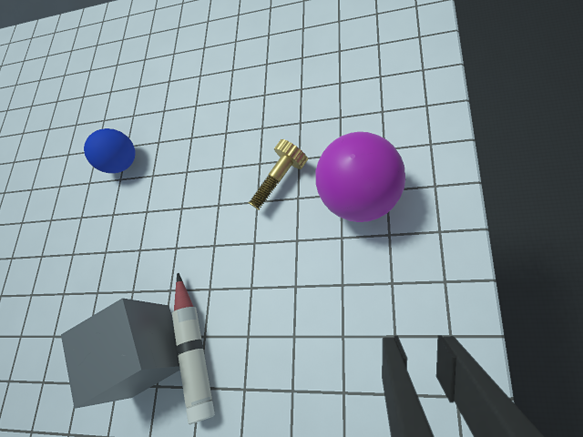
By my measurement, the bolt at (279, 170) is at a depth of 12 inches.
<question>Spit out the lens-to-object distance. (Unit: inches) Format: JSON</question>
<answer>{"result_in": 12}</answer>
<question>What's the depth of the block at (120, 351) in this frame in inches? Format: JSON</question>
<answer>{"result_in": 10.2}</answer>
